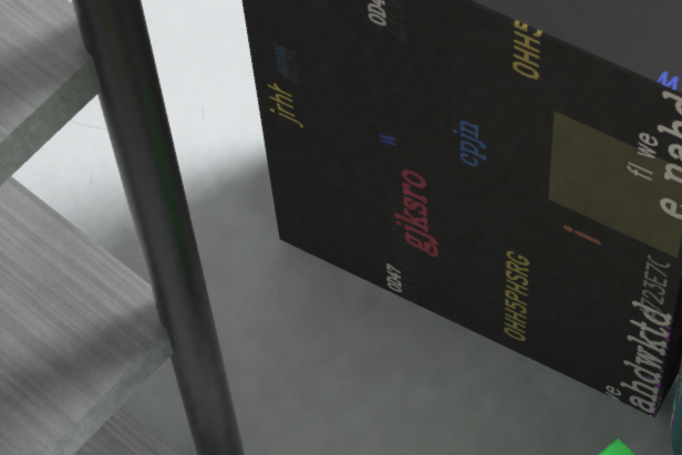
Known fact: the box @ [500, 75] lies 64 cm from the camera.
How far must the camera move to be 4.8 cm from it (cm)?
59.2
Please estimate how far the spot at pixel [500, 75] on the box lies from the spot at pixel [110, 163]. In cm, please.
23.6
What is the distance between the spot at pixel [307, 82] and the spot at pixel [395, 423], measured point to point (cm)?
13.9
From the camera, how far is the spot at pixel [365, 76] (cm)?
68.2
